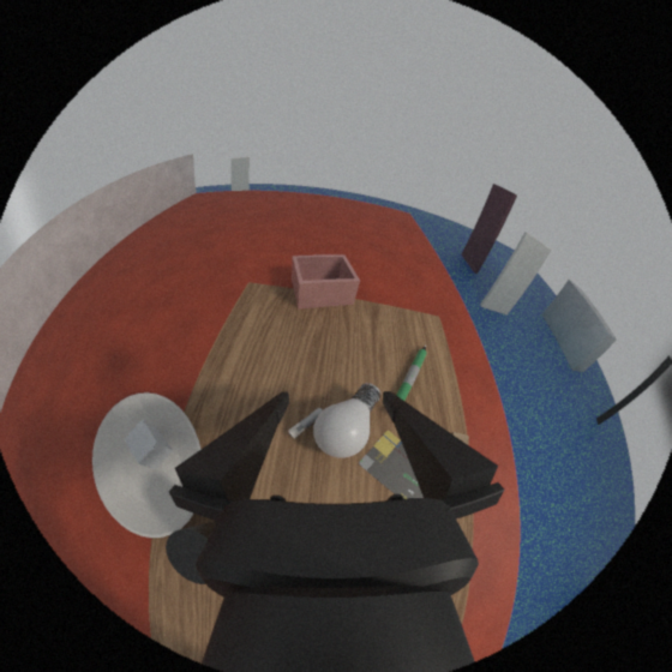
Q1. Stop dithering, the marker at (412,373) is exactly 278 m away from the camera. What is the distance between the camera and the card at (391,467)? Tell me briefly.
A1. About 207 millimetres.

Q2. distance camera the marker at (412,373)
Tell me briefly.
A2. Roughly 278 millimetres. The 278 m figure must have the wrong number or unit.

